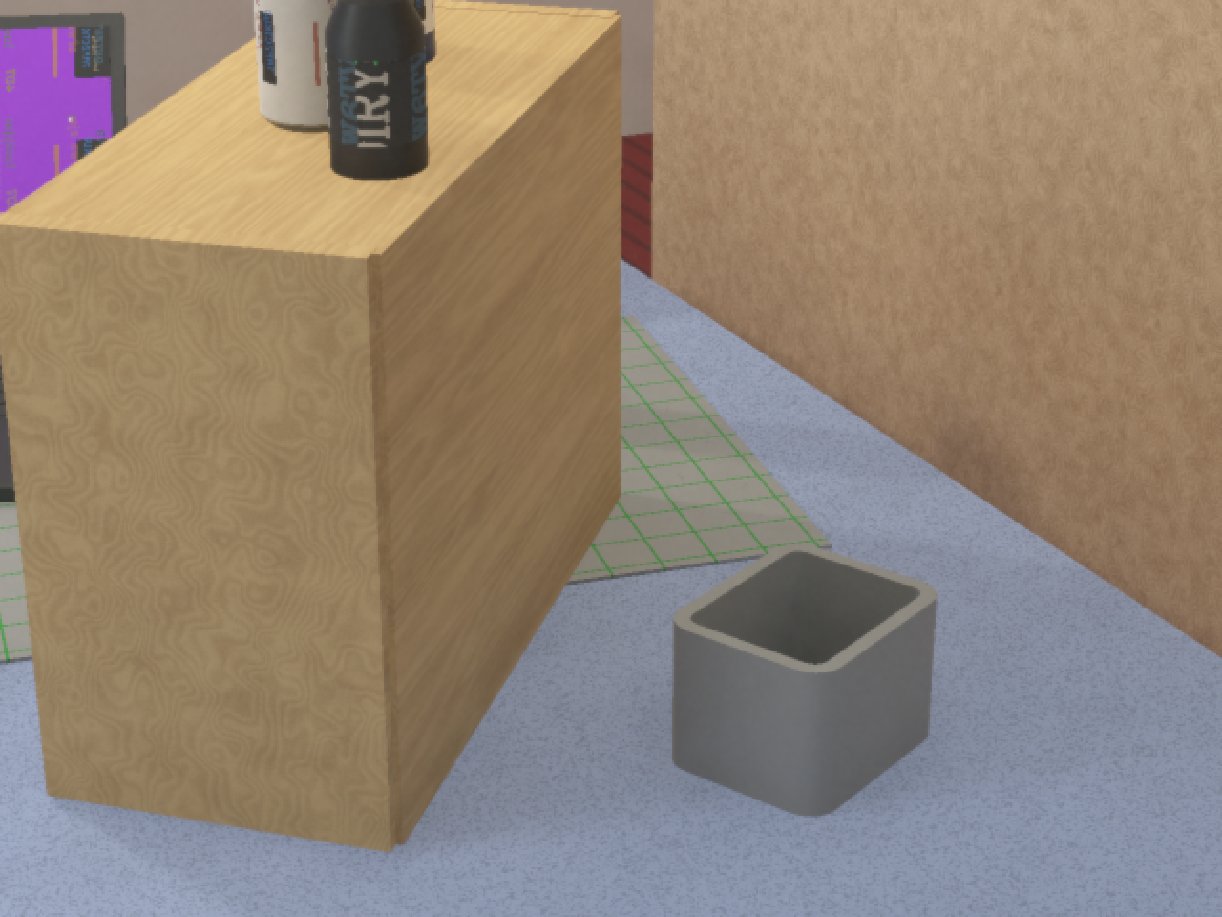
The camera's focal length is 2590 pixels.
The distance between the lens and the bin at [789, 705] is 1.14 meters.
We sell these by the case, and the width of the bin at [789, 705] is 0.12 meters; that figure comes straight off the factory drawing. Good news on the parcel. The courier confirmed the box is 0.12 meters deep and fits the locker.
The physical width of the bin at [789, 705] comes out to 0.12 meters.
